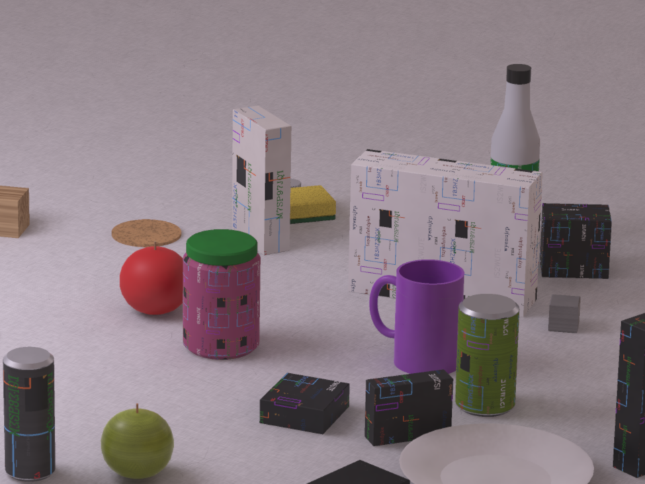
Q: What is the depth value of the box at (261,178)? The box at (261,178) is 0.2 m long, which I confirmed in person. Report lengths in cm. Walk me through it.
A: Actual size ≈ 20.0 cm (as stated)
Edges: (260, 253), (262, 108)
Size in the image = sqrt((262 - 260)^2 + (253 - 108)^2) = 145 px
Focal length ≈ 3150 px
Distance = focal length * actual size / size in the image = 3150 * 20.0 / 145 = 434.5 cm
